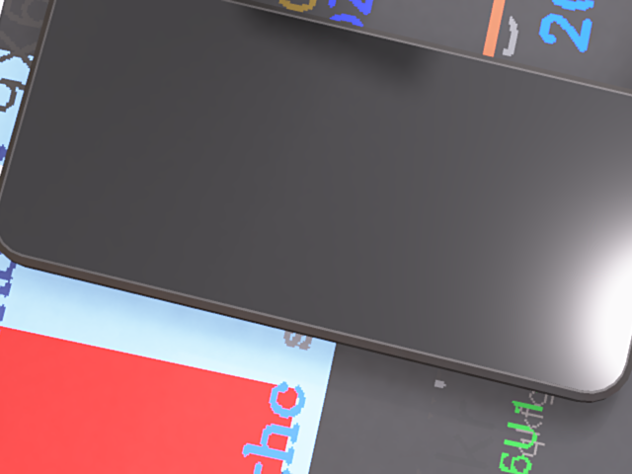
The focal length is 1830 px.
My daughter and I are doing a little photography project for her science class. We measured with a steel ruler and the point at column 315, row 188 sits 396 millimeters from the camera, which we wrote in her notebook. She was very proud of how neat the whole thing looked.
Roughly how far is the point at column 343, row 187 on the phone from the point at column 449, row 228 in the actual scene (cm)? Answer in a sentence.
I get 2.5 centimeters.
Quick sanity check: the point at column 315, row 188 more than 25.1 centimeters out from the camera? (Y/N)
Y
